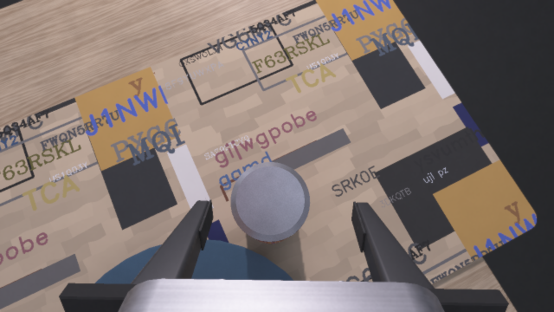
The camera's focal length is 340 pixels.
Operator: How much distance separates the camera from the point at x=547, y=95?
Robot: ~105.6 cm
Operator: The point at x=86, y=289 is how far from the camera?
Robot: ~10.3 cm
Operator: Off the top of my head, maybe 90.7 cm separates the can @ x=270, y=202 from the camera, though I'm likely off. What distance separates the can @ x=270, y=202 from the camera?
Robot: ~22.2 cm
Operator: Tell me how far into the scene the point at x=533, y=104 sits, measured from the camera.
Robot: ~104.7 cm
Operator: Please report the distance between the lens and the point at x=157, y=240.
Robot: ~34.4 cm
